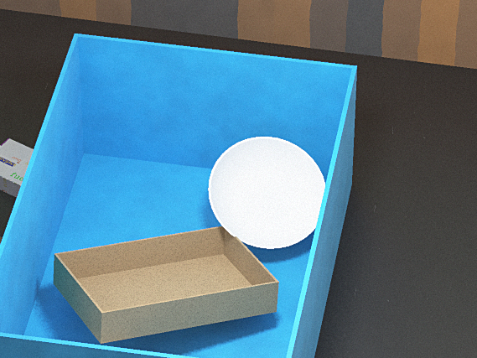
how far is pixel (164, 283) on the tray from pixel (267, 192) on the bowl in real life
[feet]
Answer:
About 0.7 feet.
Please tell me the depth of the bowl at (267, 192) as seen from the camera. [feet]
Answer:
About 12.2 feet.
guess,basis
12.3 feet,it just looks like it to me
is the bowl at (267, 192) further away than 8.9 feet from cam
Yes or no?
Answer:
Yes.
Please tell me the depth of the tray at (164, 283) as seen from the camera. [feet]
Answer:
About 11.8 feet.
